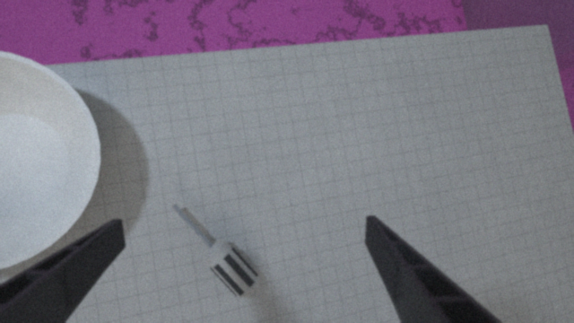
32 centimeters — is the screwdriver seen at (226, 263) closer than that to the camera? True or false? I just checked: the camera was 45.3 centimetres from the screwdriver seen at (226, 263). false
